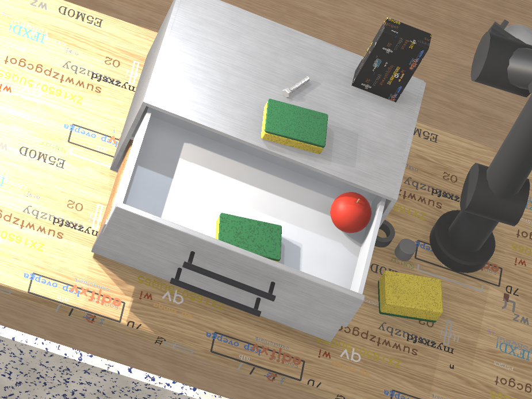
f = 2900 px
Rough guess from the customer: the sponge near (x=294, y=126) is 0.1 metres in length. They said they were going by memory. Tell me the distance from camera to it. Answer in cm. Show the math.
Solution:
Physical size ≈ 11.5 cm
Opposite edges: (263, 118), (325, 134)
Size in pixels = √((325 − 263)² + (134 − 118)²) = 64 px
Distance = focal length × physical size / size in pixels = 2900 × 11.5 / 64 = 521.1 cm
